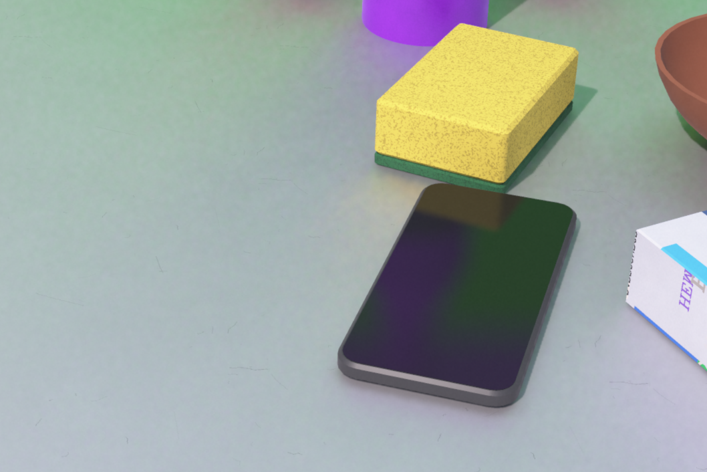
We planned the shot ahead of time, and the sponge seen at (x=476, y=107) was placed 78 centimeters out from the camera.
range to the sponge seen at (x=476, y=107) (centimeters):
78
